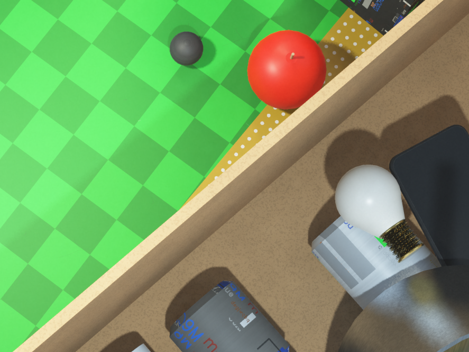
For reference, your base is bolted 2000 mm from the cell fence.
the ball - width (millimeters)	30
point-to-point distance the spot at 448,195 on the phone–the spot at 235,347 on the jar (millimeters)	216
